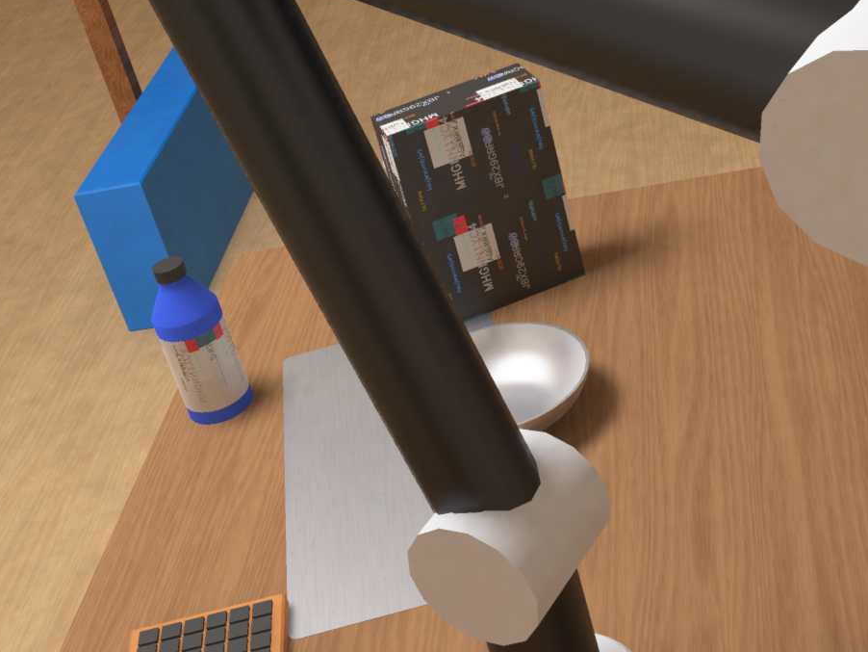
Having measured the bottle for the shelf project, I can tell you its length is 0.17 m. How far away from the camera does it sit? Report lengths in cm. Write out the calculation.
Physical size = 17.0 cm (given)
Opposite edges: (165, 258), (226, 420)
Apparent size = √((226 - 165)² + (420 - 258)²) = 173 px
Focal length ≈ 1560 px
Distance = focal length × physical size / apparent size = 1560 × 17.0 / 173 = 153.3 cm
